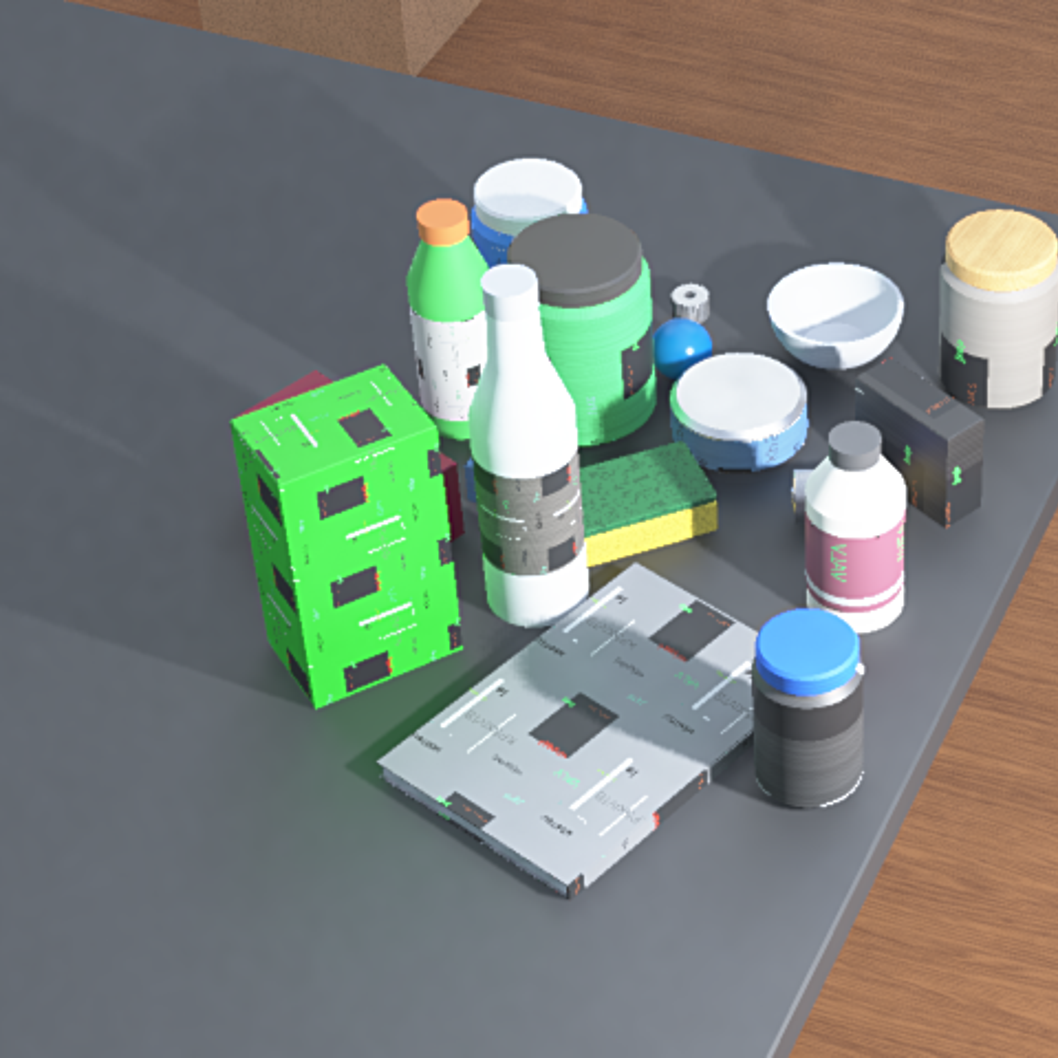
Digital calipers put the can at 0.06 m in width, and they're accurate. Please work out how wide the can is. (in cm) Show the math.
True span ≈ 6.0 cm, as given
No estimate is needed, so the answer is 6.0 cm.
